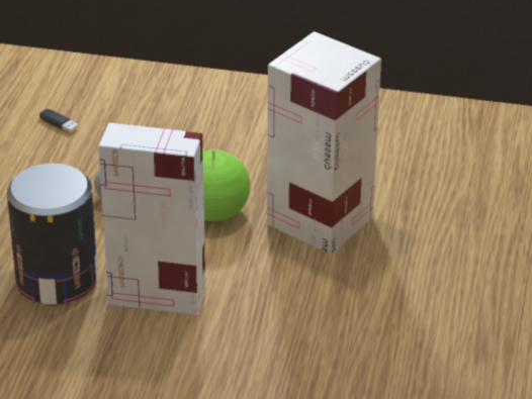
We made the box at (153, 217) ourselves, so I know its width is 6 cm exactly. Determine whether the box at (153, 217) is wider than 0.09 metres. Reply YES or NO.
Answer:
NO
